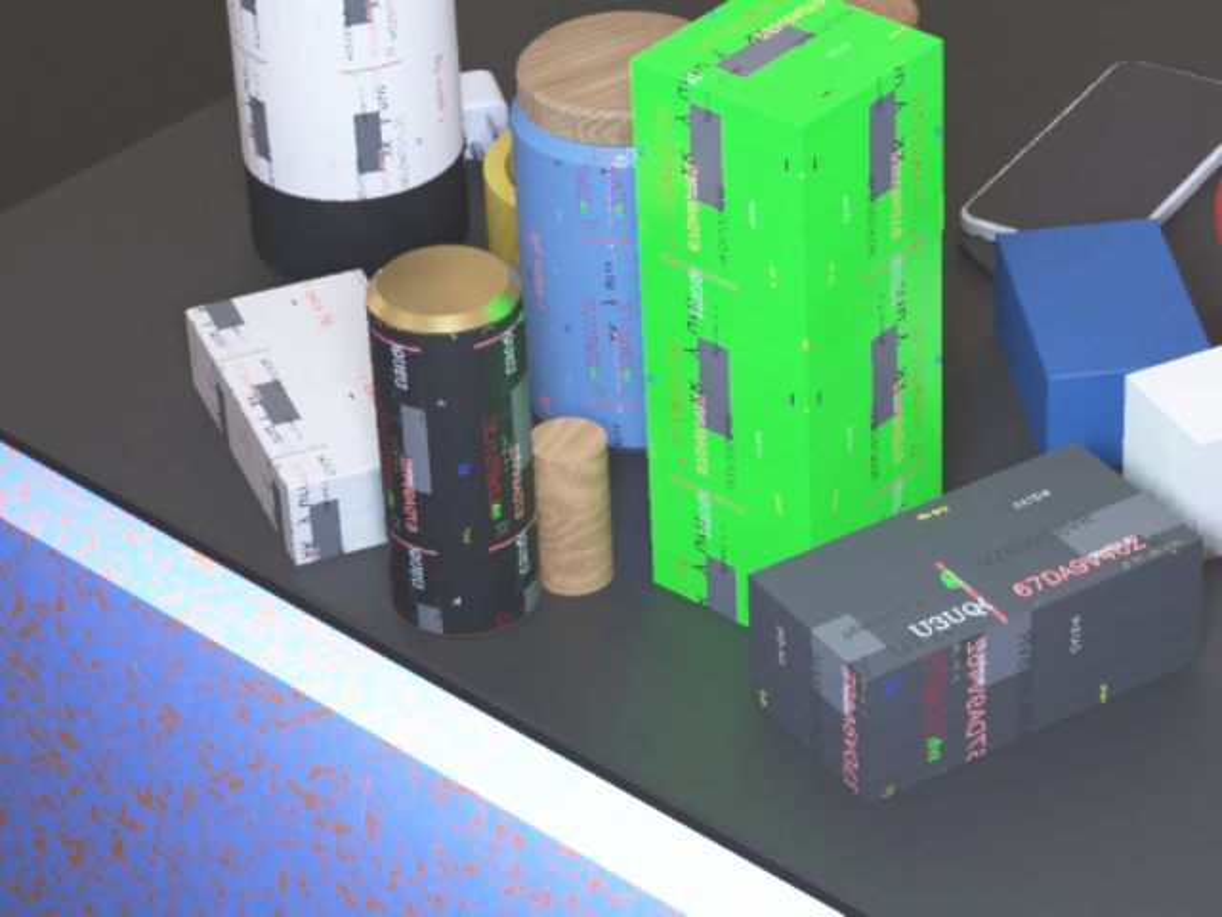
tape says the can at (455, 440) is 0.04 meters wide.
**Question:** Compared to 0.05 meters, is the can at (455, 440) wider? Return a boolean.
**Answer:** false

